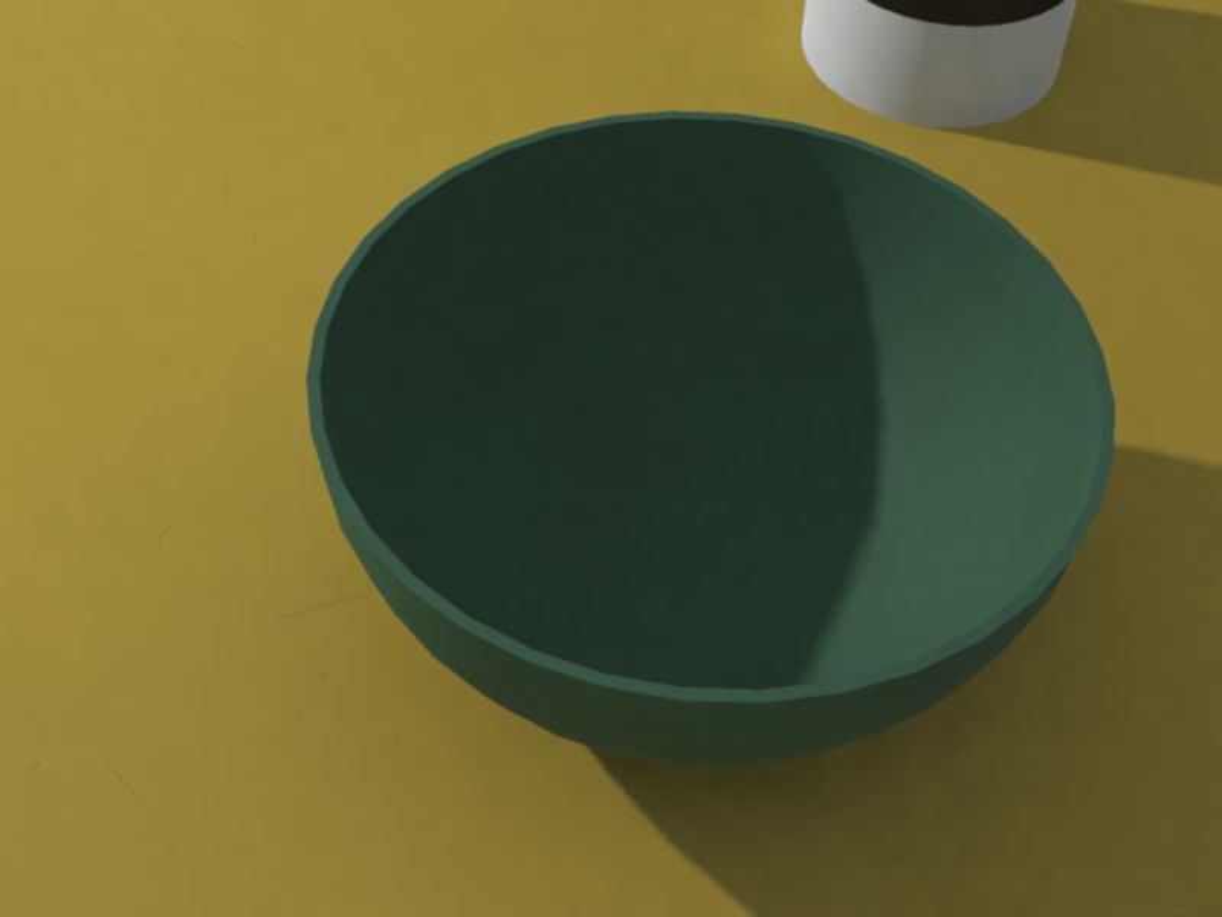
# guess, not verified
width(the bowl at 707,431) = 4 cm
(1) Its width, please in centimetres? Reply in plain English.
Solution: The width of the bowl at 707,431 is 18.1 centimeters.
